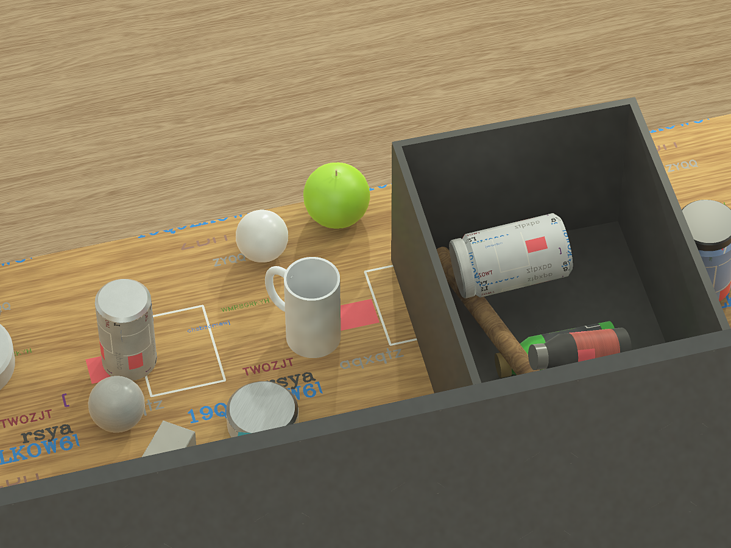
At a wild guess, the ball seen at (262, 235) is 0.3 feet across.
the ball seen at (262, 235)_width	0.2 feet
